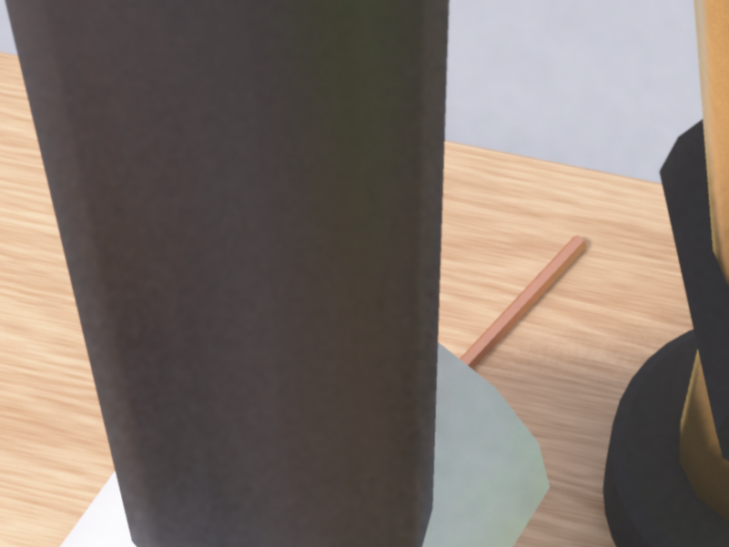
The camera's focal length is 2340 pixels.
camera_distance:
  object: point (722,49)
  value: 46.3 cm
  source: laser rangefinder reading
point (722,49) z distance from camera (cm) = 46.3
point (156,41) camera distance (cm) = 32.2
